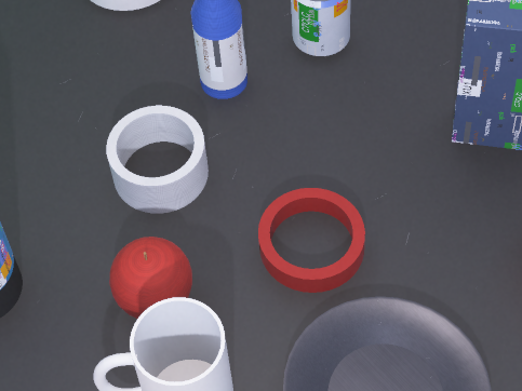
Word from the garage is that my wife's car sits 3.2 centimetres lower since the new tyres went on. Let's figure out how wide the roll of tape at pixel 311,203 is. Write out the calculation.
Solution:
Distance ≈ 109.4 cm
Edges: (258, 240), (364, 240)
Apparent size = 364 - 258 = 106 px
Focal length ≈ 1200 px
True size = distance · apparent size / focal length = 109.4 · 106 / 1200 = 9.7 cm
